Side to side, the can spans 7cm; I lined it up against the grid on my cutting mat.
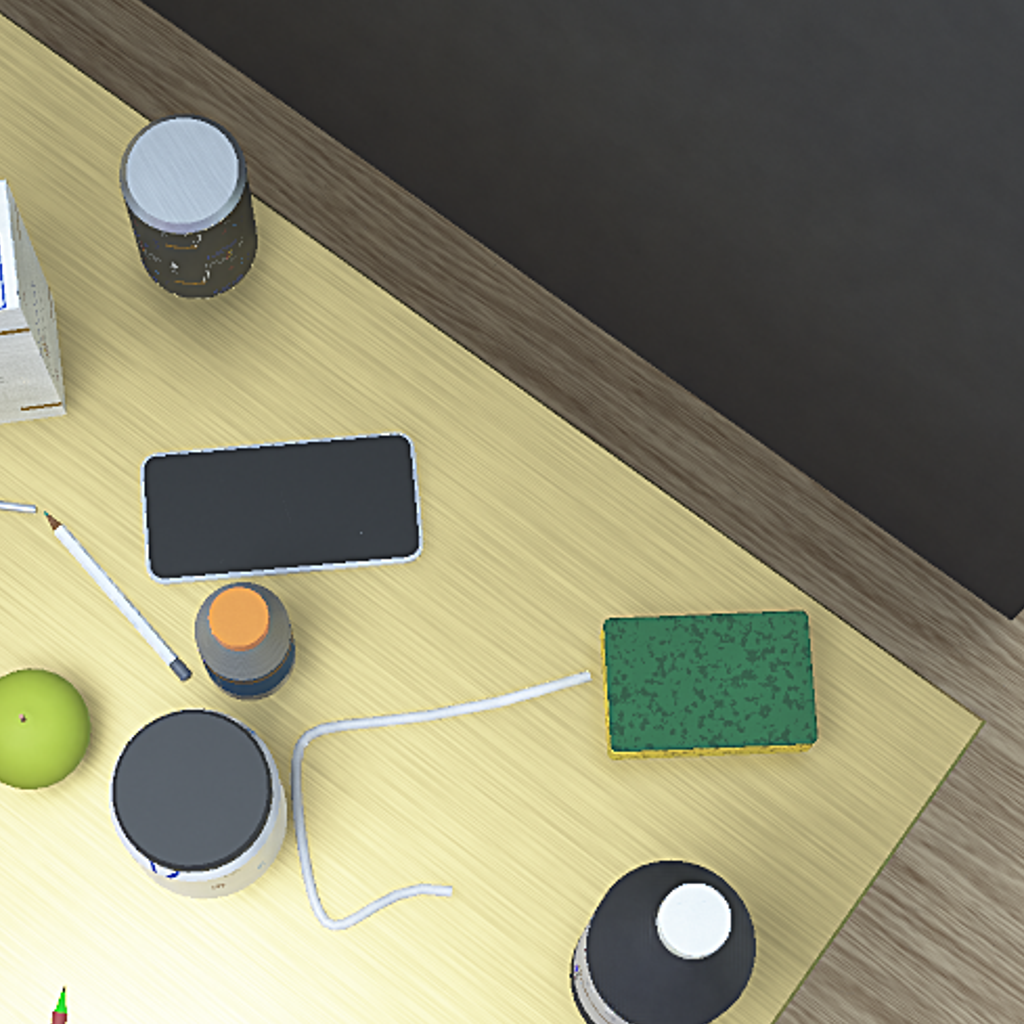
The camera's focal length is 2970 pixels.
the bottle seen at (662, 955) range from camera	144cm
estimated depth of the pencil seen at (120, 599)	178cm
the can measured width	7cm
